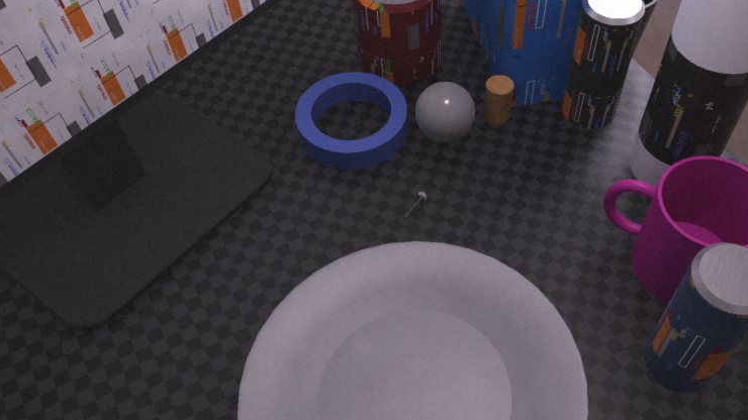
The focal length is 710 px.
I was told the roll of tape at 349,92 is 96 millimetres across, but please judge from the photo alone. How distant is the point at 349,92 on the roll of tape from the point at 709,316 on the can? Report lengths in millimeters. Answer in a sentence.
My estimate is 416 millimetres.
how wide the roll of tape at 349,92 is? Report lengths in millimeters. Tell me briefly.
Maybe 104 millimetres.
